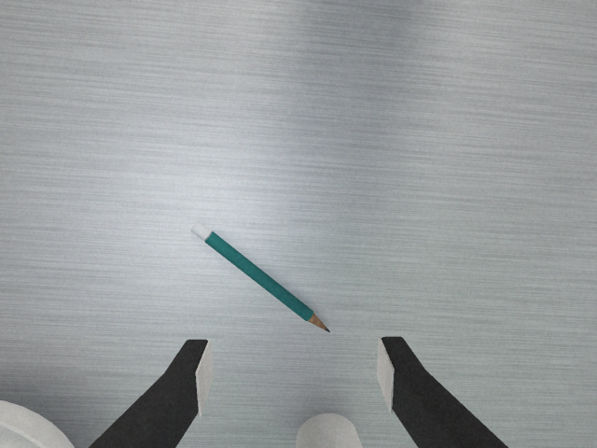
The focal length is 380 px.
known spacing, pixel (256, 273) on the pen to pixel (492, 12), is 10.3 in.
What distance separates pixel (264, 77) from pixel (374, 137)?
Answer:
3.7 in
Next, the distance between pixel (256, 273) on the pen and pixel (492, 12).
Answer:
Using the given value, 10.3 in.
